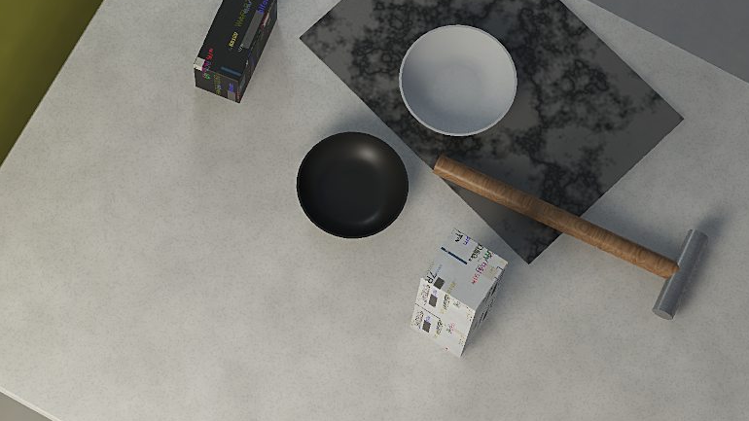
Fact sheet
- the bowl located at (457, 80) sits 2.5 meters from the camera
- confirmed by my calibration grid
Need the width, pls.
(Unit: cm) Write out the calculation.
Depth = 250.0 cm (given)
Edges: (399, 80), (517, 80)
Apparent size = 517 - 399 = 118 px
Focal length ~ 2240 px
True size = depth * apparent size / focal length = 250.0 * 118 / 2240 = 13.2 cm
